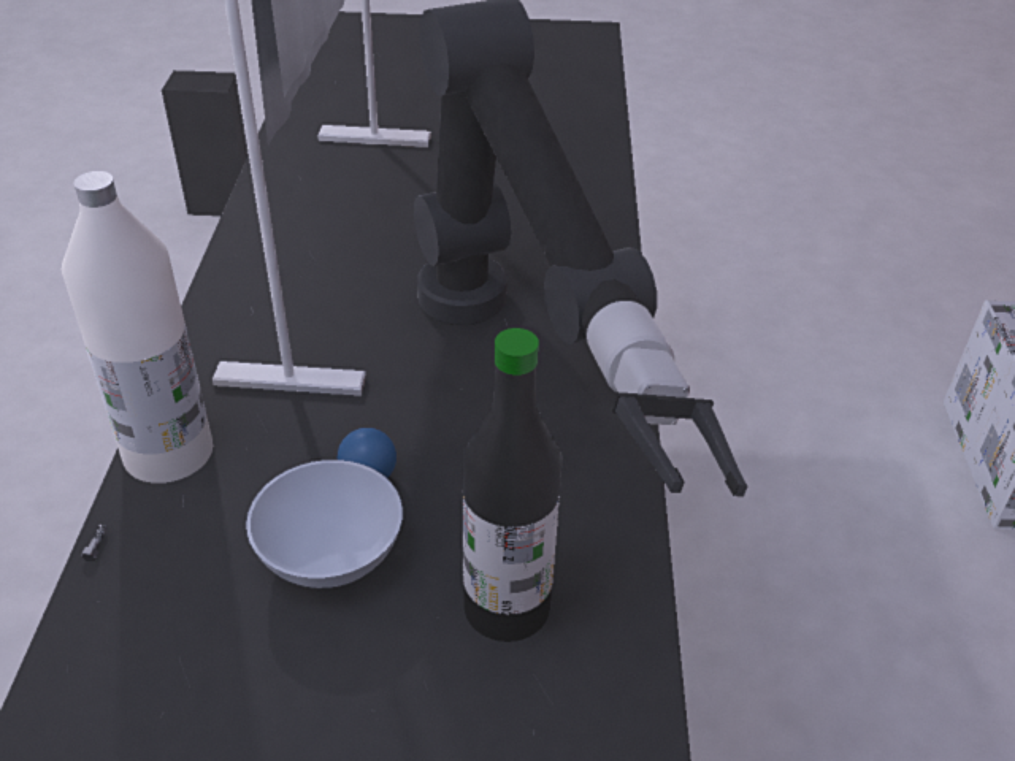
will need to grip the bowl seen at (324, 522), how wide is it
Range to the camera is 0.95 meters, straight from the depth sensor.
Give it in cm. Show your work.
Distance from the camera = 95.0 cm (from the question)
Edge pixels: (275, 571), (375, 471)
Size in pixels = √((375 - 275)² + (571 - 471)²) = 141 px
Focal length ≈ 1040 px
Actual size = distance from the camera · size in pixels / focal length = 95.0 · 141 / 1040 = 12.9 cm
